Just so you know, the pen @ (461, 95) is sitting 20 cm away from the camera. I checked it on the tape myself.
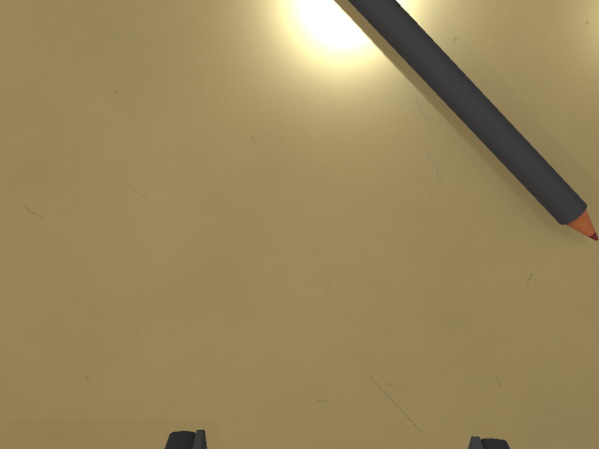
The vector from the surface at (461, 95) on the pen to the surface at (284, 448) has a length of 14.7 cm.
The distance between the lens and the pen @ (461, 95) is 20 cm.
